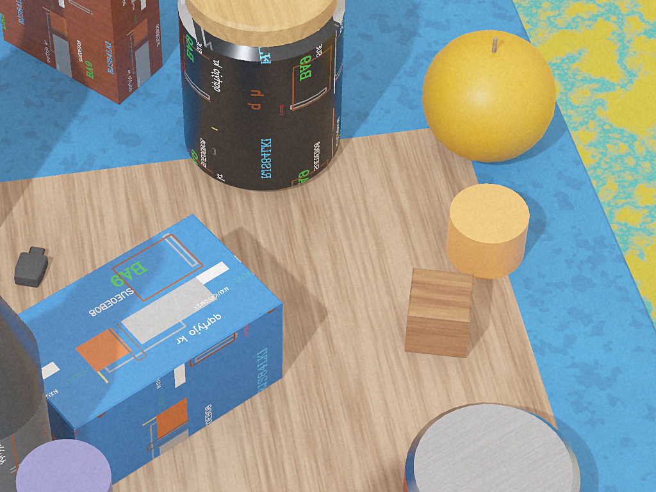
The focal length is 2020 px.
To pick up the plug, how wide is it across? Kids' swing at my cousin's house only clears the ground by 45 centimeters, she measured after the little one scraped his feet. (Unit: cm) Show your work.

Depth ≈ 108.8 cm
Edge pixels: (17, 264), (46, 269)
Size in the image = √((46 − 17)² + (269 − 264)²) = 29 px
Real size = depth × size in the image ÷ focal length = 108.8 × 29 ÷ 2020 = 1.6 cm
